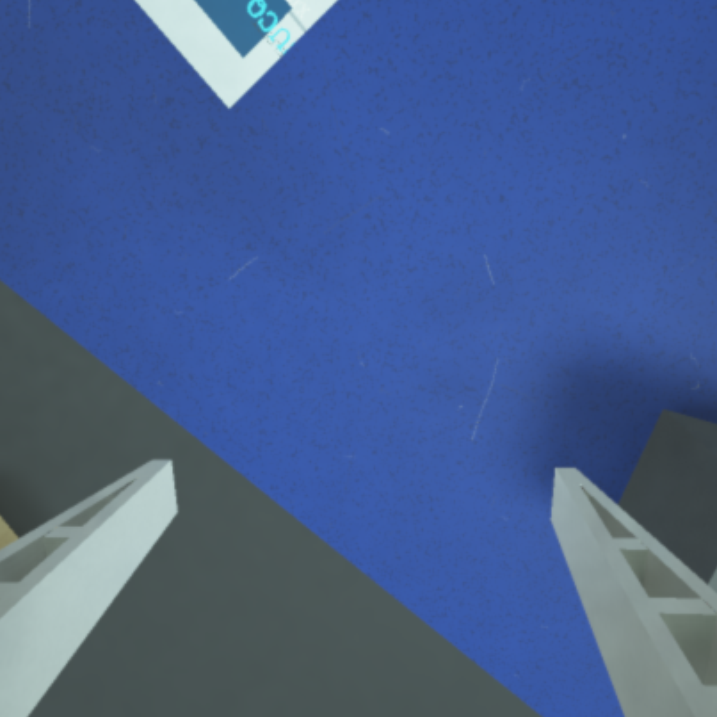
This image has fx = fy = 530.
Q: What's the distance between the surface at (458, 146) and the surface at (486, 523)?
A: Around 5 inches
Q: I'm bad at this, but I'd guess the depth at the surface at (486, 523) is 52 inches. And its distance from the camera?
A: Around 7.3 inches
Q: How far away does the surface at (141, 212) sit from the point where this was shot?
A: Around 6.4 inches
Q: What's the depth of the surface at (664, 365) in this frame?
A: Around 6.4 inches
